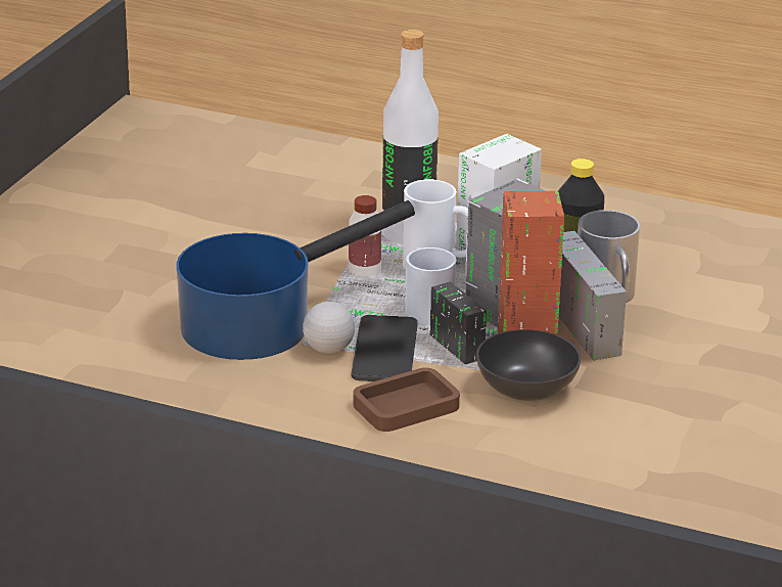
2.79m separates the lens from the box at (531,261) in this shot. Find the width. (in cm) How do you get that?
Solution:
Distance = 279.0 cm (your figure)
Edge pixels: (501, 261), (561, 263)
Apparent span = sqrt((561 - 501)^2 + (263 - 261)^2) = 60 px
Focal length ≈ 2230 px
Actual span = distance * apparent span / focal length = 279.0 * 60 / 2230 = 7.5 cm
